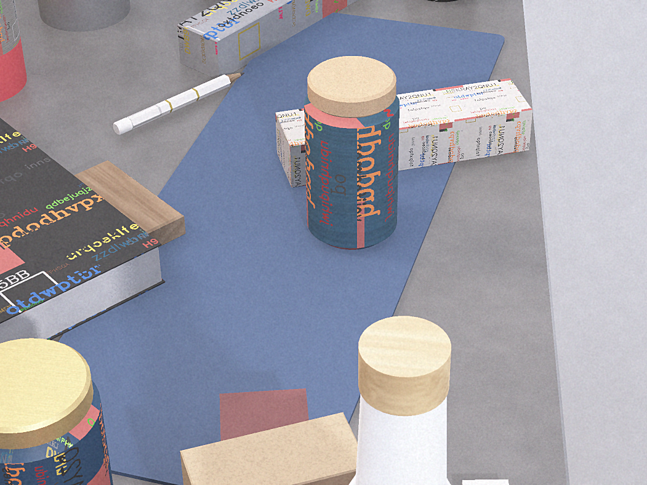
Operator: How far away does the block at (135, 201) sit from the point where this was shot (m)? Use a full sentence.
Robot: The range from the camera to the block at (135, 201) is 1.011 m.
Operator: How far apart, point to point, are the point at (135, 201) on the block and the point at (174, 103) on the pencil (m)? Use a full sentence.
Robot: The Euclidean distance from the point at (135, 201) on the block to the point at (174, 103) on the pencil measures 0.15 m.
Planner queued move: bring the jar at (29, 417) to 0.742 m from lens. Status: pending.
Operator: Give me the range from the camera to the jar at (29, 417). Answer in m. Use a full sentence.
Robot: In camera coordinates, the jar at (29, 417) has a depth of 0.707 m.
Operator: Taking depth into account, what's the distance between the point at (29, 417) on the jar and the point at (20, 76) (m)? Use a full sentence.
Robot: Between the point at (29, 417) on the jar and the point at (20, 76), the distance is 0.524 m.
